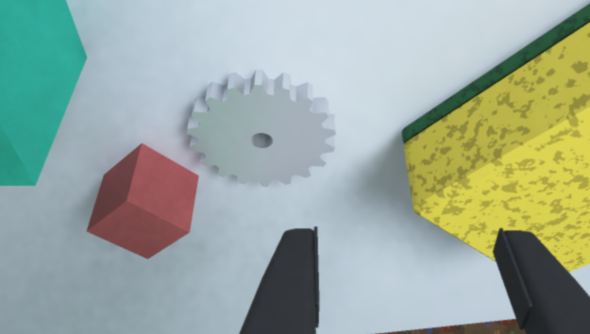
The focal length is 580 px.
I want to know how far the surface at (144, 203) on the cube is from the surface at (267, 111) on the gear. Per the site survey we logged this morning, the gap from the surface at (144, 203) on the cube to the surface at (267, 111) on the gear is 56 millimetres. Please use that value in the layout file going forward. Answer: 56 millimetres
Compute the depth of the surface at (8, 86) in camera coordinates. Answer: 140 millimetres
